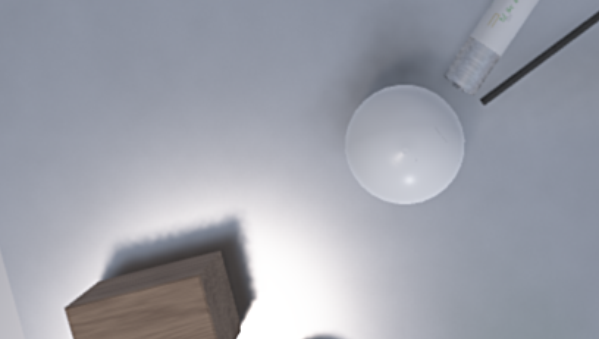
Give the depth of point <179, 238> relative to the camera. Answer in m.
Point <179, 238> sits 0.486 metres from the camera.

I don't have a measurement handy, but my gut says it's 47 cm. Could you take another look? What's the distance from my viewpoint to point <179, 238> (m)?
The depth at point <179, 238> is 0.486 metres.

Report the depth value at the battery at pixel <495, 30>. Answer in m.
The battery at pixel <495, 30> sits 0.437 metres from the camera.

